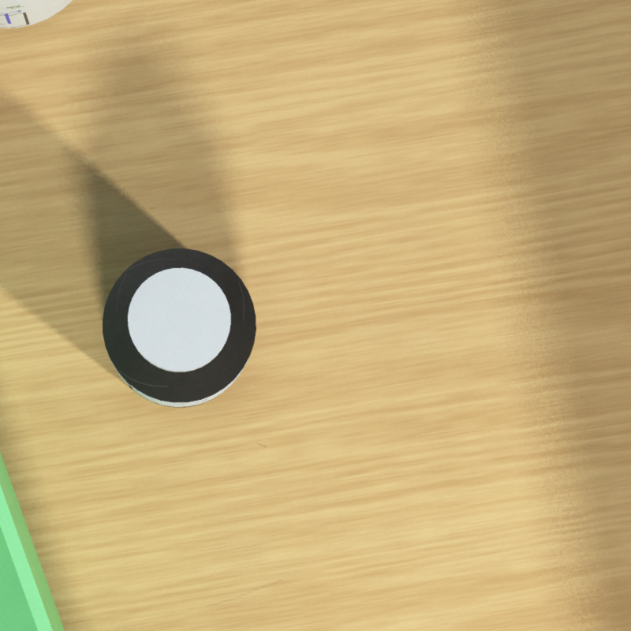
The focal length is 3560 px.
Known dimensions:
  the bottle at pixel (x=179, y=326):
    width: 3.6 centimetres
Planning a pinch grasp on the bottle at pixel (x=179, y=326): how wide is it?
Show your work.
Actual size = 3.6 cm (your figure)
So the width is 3.6 cm.
